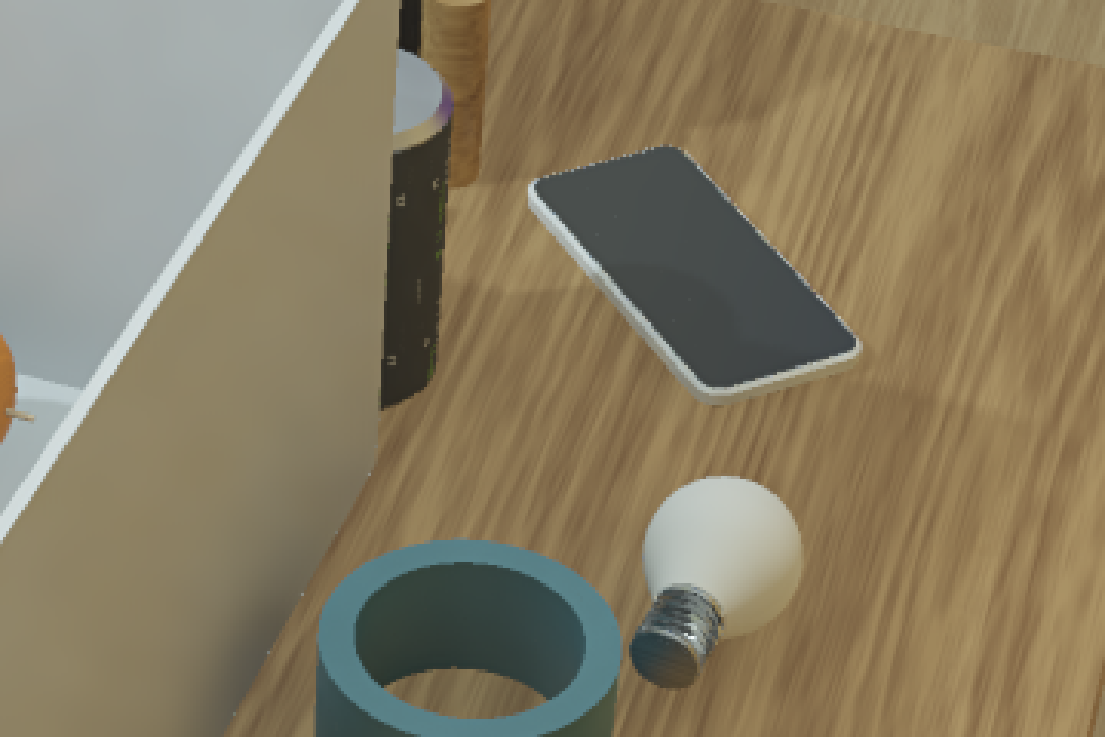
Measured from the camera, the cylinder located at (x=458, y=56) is 145 cm away.
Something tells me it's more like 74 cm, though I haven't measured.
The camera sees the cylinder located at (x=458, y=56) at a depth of 145 cm.
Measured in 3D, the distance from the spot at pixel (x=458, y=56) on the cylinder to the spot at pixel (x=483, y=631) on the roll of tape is 28 cm.
